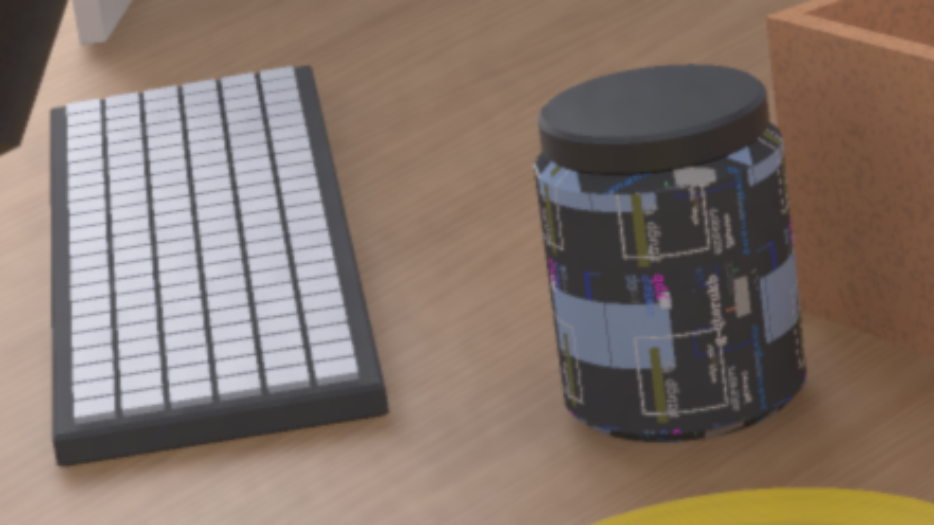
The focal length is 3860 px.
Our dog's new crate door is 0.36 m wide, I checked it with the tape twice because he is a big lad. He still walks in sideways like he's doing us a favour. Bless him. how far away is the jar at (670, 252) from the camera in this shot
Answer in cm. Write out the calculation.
Physical size: about 8.7 cm
Opposite edges: (546, 269), (790, 238)
Size in the image = sqrt((790 - 546)^2 + (269 - 238)^2) = 246 px
Distance = focal length * physical size / size in the image = 3860 * 8.7 / 246 = 136.5 cm
